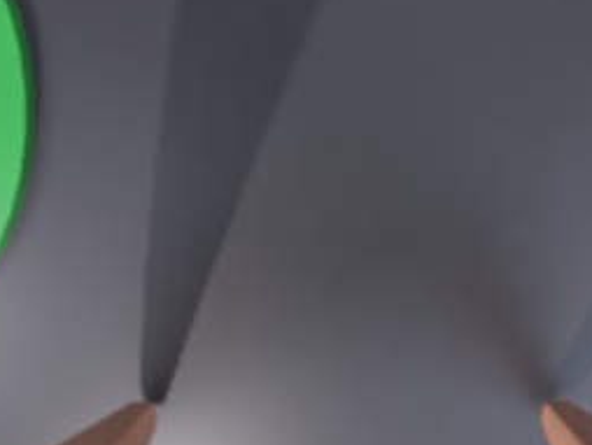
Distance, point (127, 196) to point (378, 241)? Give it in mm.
roughly 49 mm
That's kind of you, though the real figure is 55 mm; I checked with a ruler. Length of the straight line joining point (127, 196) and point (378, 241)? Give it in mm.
55 mm
